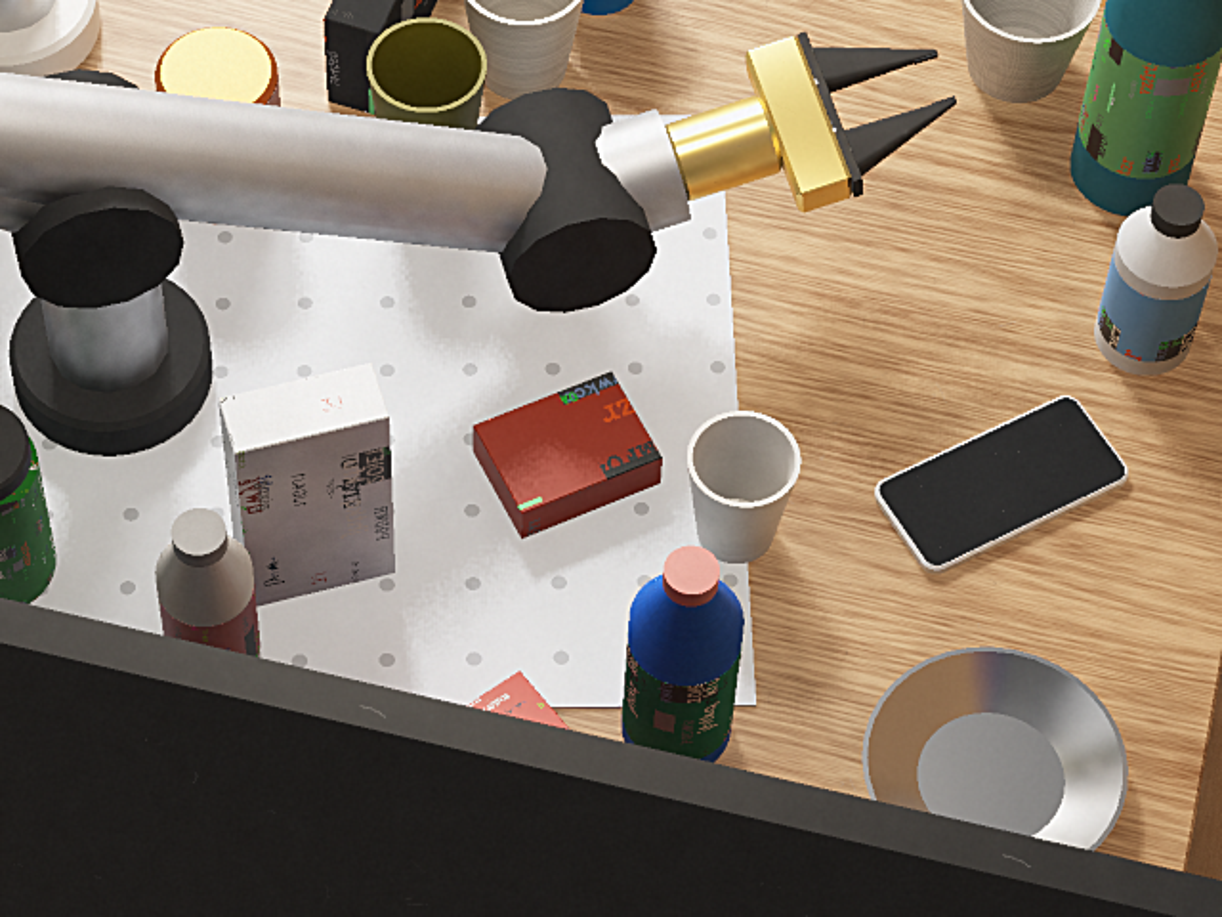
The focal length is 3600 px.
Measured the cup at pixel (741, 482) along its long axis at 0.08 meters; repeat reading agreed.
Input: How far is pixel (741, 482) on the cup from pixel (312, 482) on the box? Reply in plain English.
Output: I get 0.24 meters.
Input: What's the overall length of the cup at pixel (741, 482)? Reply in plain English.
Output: It's 0.08 meters long.
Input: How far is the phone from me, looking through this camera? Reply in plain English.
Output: It's 1.88 meters away.
